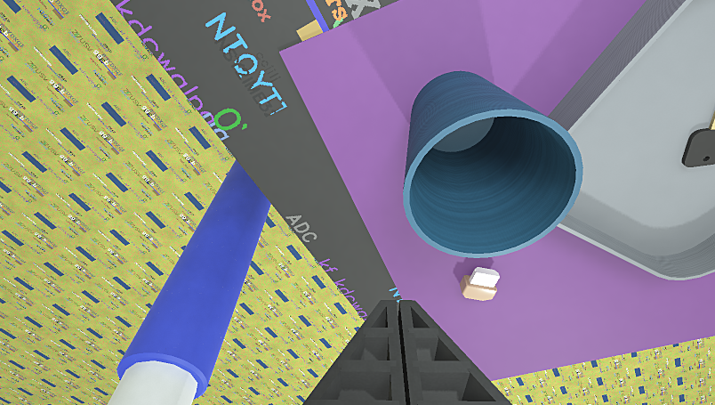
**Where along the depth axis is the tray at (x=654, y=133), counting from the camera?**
25.9 cm.

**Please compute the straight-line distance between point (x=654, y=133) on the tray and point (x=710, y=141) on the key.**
3.8 cm.

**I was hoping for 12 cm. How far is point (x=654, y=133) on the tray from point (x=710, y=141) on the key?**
3.8 cm.

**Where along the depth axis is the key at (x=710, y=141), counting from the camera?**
25.7 cm.

